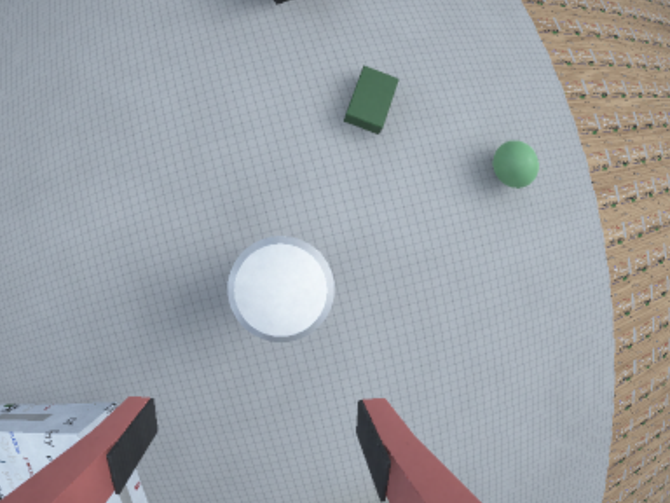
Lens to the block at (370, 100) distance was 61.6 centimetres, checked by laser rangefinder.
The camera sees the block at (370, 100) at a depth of 61.6 centimetres.
